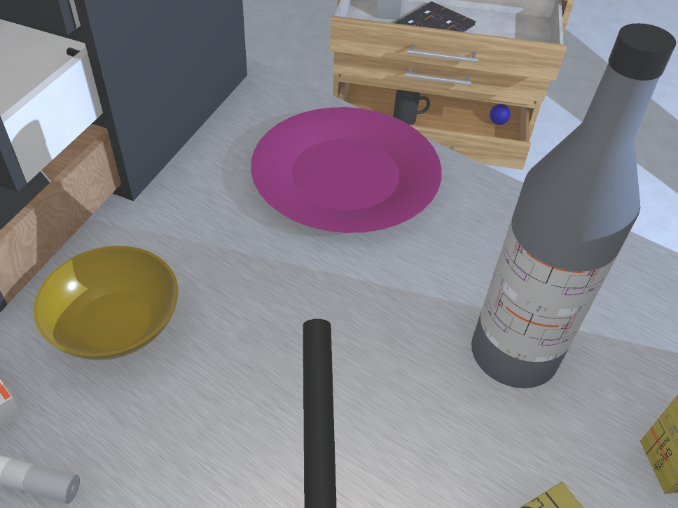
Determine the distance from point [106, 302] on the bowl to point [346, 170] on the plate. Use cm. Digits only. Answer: 29
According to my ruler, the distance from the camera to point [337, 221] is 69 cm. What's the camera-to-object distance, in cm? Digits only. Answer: 69
